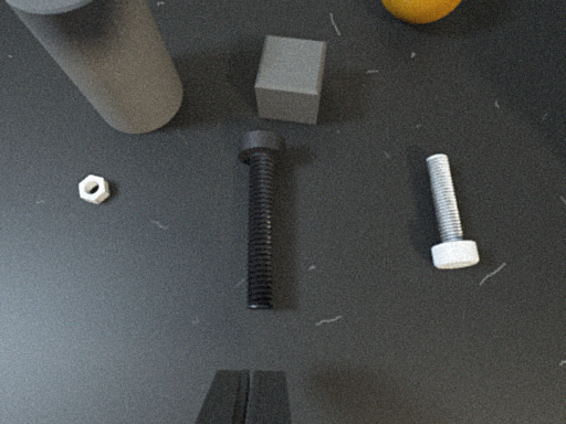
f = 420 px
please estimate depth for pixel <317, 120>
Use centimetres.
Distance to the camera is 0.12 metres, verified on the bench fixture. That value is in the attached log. 12 centimeters
